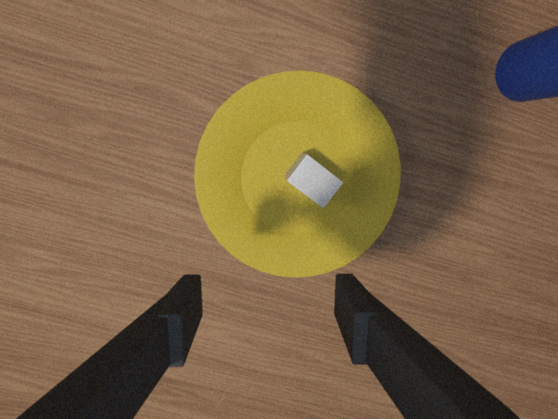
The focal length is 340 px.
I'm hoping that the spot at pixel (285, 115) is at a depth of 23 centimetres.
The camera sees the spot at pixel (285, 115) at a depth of 27.4 centimetres.
